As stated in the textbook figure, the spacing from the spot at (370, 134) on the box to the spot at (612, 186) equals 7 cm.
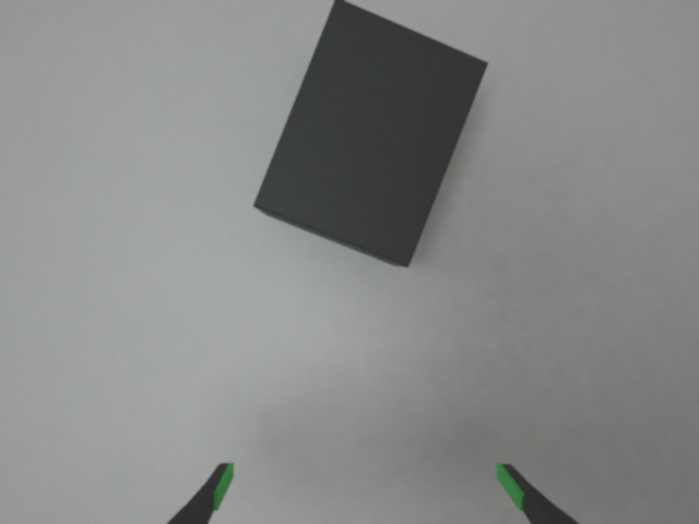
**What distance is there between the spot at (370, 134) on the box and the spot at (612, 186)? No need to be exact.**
7 cm

